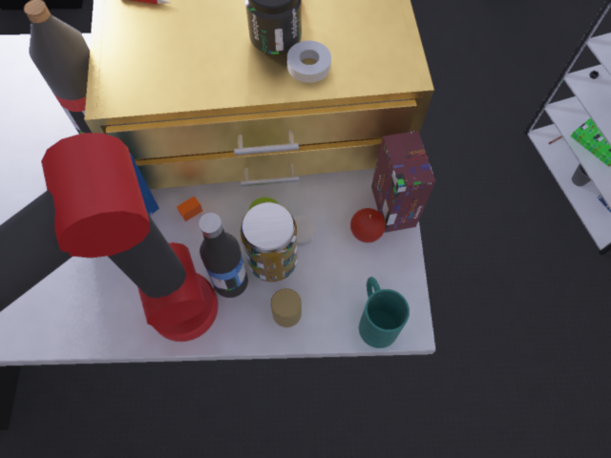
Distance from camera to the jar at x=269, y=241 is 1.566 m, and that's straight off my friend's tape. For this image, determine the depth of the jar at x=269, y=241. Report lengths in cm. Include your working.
Depth ≈ 156.6 cm (from the question)
No estimate is needed, so the answer is 156.6 cm.
